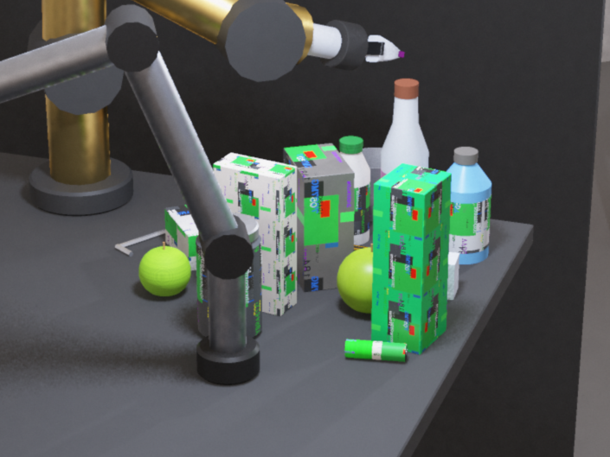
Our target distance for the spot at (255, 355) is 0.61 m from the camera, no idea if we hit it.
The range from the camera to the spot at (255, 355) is 2.13 m.
